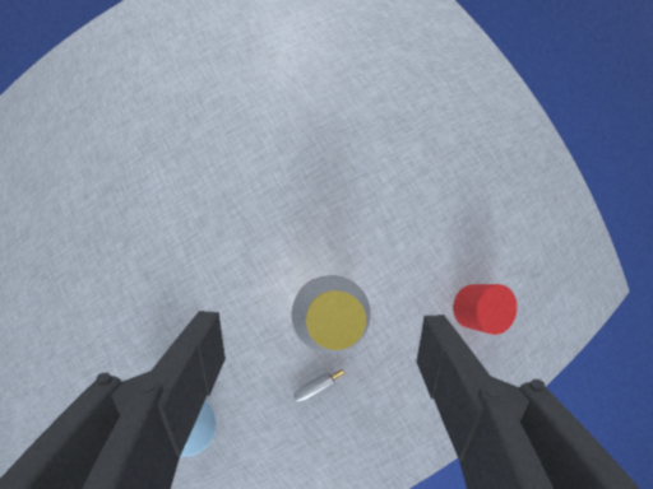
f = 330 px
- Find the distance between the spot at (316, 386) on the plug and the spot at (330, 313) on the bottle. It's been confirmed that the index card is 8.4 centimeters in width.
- 11 centimeters.
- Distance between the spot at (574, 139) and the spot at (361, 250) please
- 135.7 centimeters.
